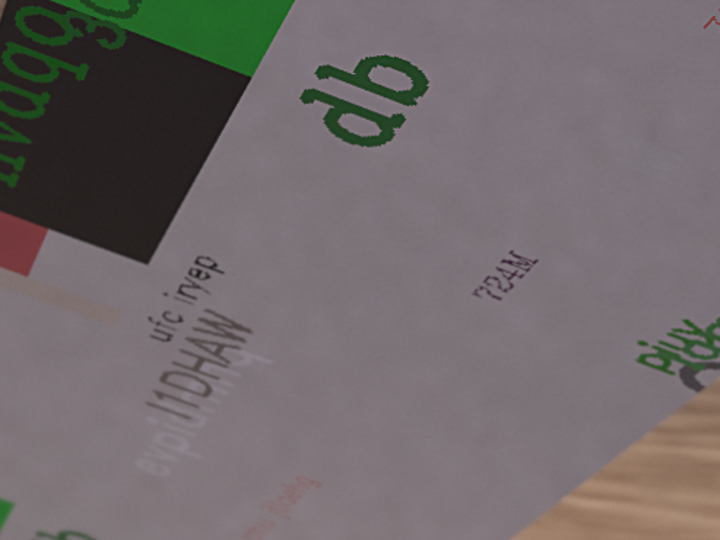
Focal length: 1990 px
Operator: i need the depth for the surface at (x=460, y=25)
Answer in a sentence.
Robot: Along the camera's viewing axis, the surface at (x=460, y=25) is 0.152 meters out.
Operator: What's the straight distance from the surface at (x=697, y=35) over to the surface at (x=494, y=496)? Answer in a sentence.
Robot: Measured point to point, the surface at (x=697, y=35) and the surface at (x=494, y=496) are 0.088 meters apart.
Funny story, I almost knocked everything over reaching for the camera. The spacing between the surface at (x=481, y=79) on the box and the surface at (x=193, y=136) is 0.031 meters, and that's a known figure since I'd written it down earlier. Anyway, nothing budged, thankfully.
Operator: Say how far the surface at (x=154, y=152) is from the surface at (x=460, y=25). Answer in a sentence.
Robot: The vector from the surface at (x=154, y=152) to the surface at (x=460, y=25) has a length of 0.039 meters.
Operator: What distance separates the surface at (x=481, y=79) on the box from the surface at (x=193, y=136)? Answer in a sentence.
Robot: Measured in 3D, the distance from the surface at (x=481, y=79) on the box to the surface at (x=193, y=136) is 0.031 meters.
